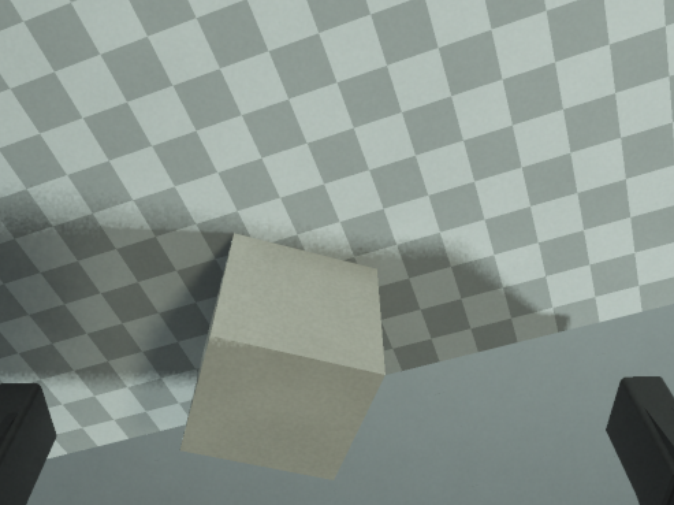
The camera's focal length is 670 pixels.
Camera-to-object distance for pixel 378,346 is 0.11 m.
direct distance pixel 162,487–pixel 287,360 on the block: 1.378 m
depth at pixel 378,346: 0.11 m
